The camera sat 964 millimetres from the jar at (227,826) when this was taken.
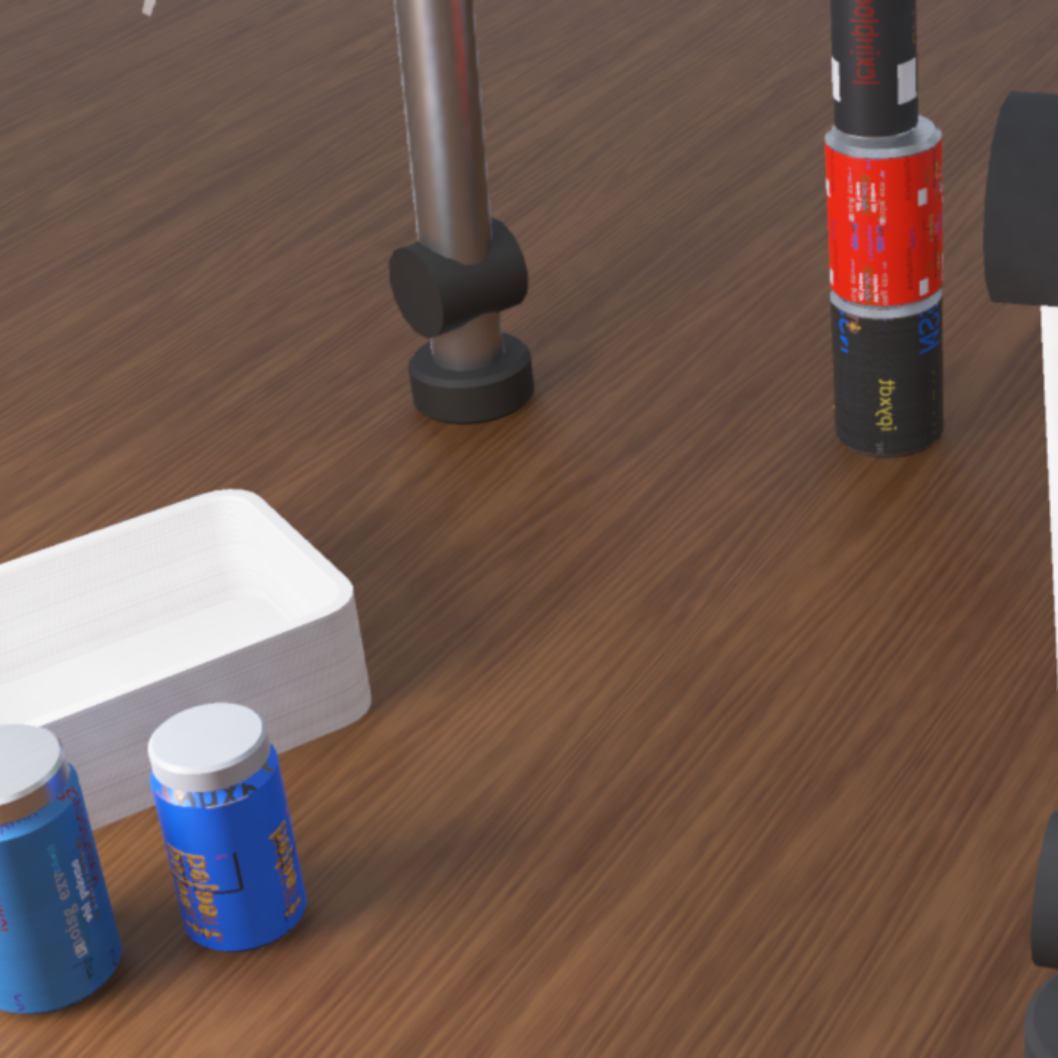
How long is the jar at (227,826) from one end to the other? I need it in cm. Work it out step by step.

Distance ≈ 96.4 cm (as stated)
Edges: (199, 705), (255, 947)
Span in the image = √((255 - 199)² + (947 - 705)²) = 248 px
Focal length ≈ 2280 px
True span = distance · span in the image / focal length = 96.4 · 248 / 2280 = 10.5 cm
